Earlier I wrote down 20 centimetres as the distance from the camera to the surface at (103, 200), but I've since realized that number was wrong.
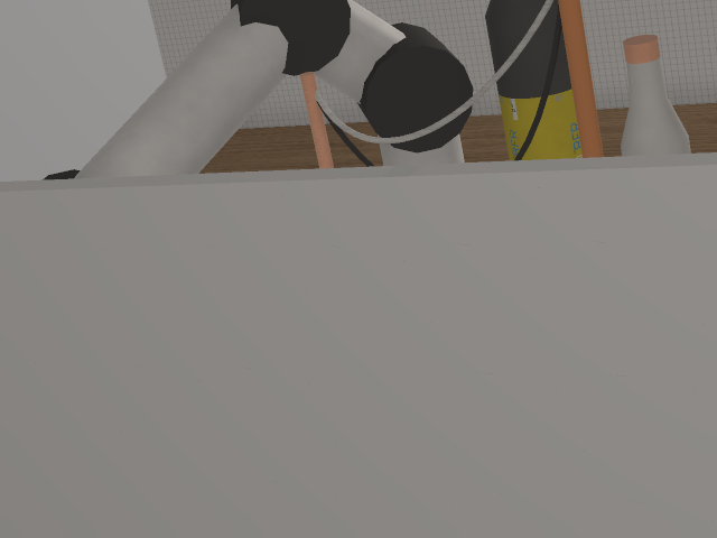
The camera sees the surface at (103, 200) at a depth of 113 centimetres.
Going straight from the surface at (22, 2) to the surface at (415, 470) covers 413 centimetres.
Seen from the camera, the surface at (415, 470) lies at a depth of 111 centimetres.
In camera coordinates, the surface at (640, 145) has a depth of 151 centimetres.
